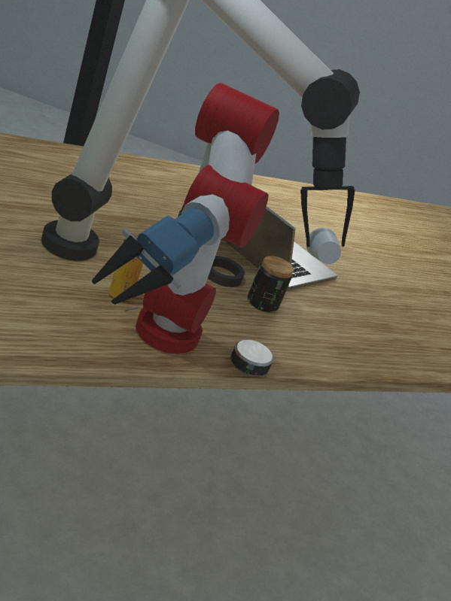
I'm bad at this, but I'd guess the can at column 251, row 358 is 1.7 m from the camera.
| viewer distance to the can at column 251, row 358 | 1.58 m |
